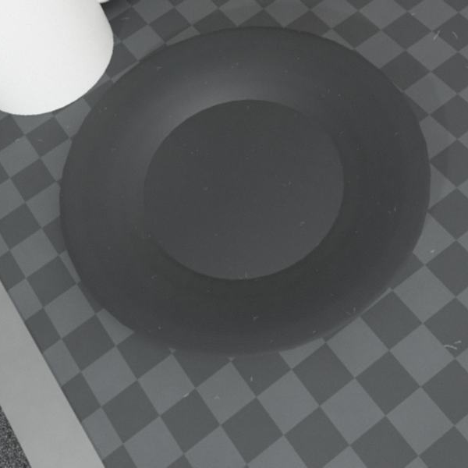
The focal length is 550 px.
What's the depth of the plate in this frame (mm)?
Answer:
283 millimeters
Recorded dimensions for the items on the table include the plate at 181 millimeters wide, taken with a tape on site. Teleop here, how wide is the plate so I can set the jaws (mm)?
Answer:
181 millimeters
